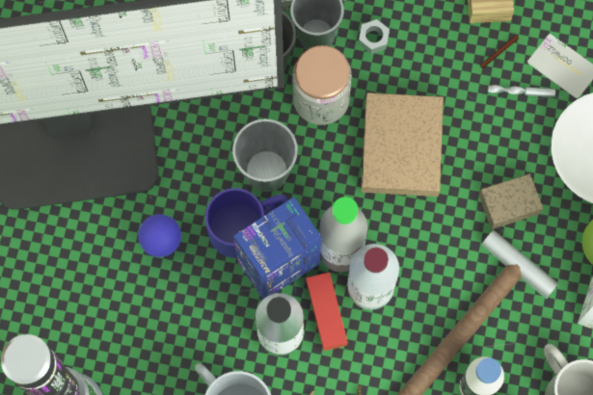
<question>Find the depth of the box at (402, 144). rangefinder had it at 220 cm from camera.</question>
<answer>Depth: 220 cm.</answer>
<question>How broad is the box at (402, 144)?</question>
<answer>10 cm wide.</answer>
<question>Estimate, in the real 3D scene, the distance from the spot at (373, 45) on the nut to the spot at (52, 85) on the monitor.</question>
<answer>47 cm</answer>
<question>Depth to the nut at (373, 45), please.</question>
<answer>That's 225 cm.</answer>
